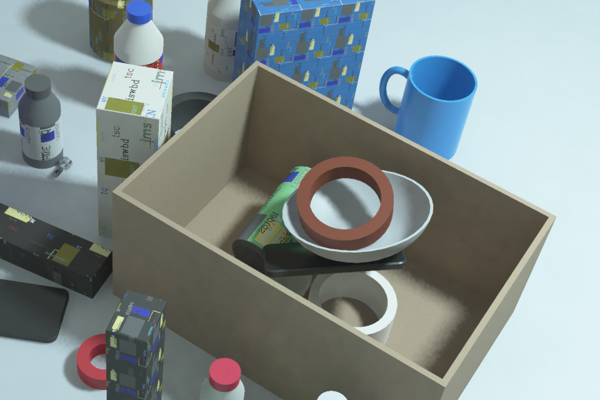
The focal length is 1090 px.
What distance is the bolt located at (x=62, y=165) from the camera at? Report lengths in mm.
Roughly 1317 mm
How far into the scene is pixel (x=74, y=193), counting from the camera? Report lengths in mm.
Roughly 1305 mm
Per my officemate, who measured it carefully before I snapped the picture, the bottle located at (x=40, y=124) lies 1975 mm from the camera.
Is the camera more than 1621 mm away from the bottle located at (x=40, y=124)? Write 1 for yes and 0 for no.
1
